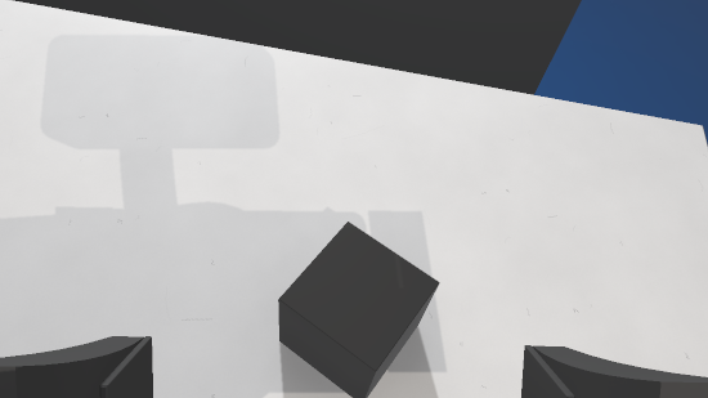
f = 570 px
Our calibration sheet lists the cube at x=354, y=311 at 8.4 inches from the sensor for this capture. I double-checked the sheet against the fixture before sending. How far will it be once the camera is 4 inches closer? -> 4.4 inches
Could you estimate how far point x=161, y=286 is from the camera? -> 10.2 inches
